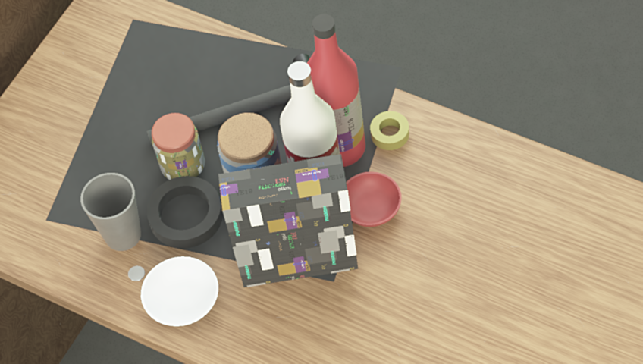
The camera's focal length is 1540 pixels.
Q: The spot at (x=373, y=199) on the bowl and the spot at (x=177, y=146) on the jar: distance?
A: 0.3 metres.
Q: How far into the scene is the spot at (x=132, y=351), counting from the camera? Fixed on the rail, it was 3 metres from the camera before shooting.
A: 3 metres.
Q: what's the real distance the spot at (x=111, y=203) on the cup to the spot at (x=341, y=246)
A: 0.34 metres.
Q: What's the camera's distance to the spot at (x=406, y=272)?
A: 2.11 metres.
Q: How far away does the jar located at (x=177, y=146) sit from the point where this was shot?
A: 2.15 metres.
